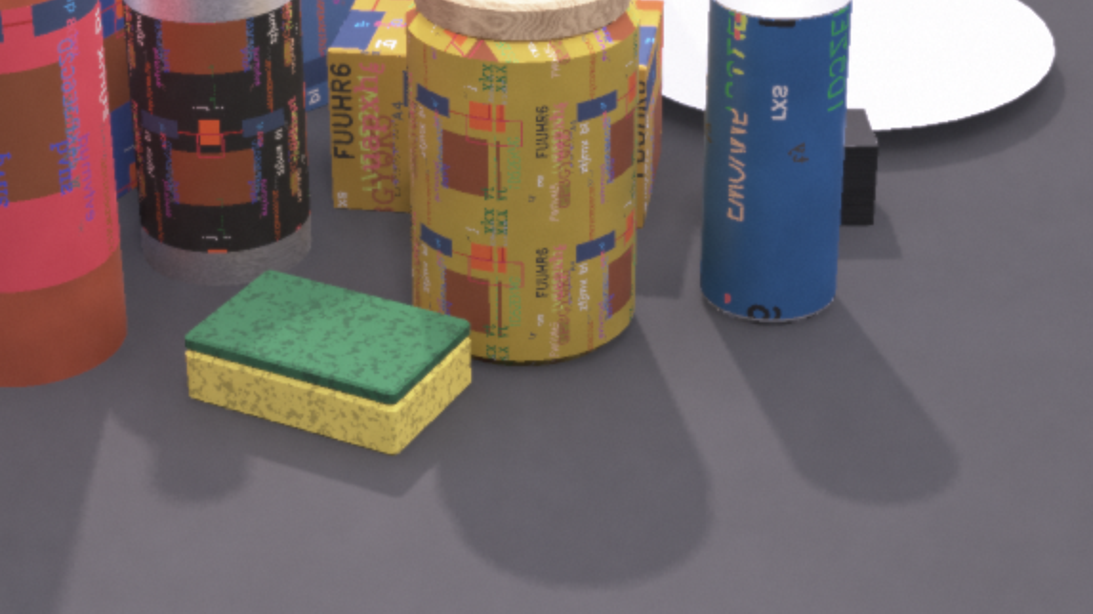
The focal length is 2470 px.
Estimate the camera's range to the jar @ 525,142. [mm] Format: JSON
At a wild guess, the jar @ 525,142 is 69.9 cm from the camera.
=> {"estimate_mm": 875}
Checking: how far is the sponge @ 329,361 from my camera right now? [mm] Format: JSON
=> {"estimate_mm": 873}
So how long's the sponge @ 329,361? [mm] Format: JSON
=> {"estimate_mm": 97}
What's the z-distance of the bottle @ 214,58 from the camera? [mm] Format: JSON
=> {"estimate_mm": 937}
